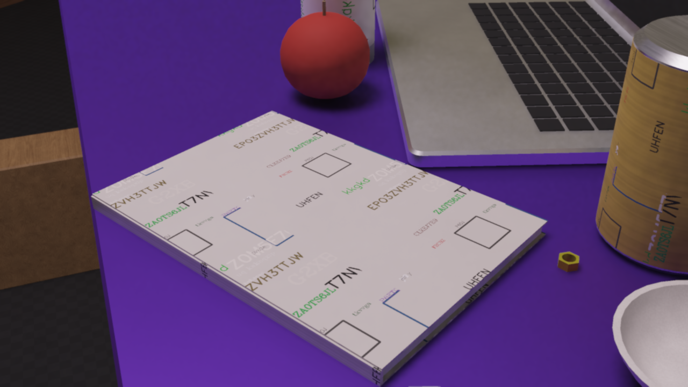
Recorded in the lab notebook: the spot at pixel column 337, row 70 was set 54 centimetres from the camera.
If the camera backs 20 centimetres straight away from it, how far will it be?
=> 74 centimetres
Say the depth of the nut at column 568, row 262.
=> 38.9 centimetres
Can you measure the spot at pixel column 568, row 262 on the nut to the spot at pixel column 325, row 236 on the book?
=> 12.9 centimetres
